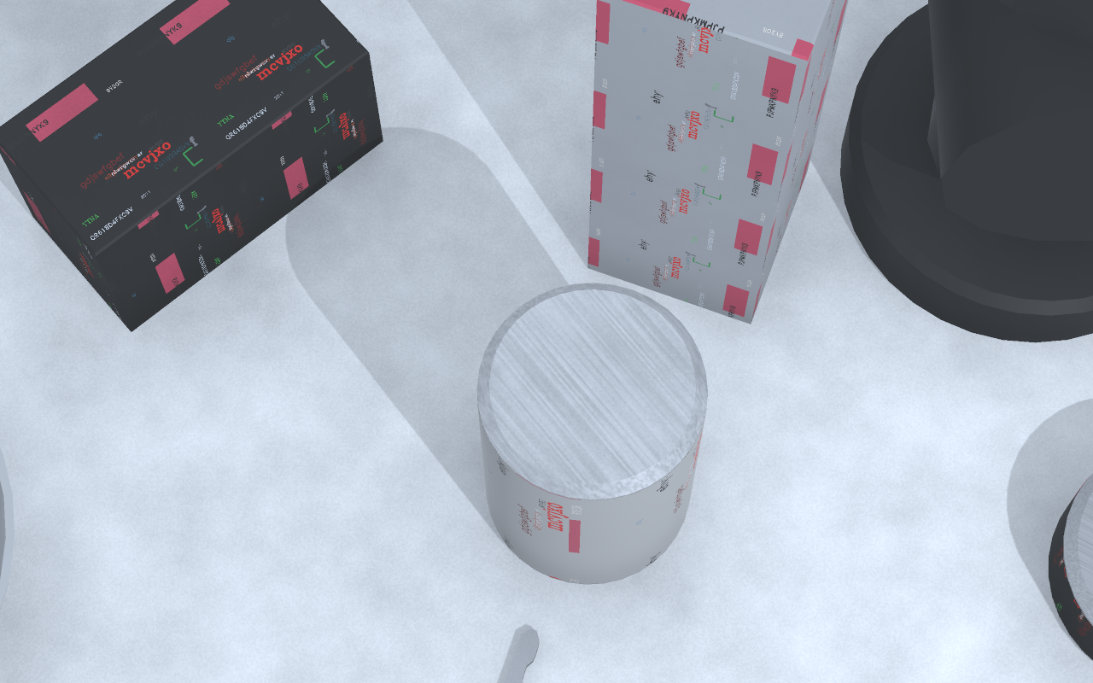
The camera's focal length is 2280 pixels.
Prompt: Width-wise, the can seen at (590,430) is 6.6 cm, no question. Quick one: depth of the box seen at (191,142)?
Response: 74.5 cm

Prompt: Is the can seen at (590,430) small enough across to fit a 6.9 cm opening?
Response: Yes

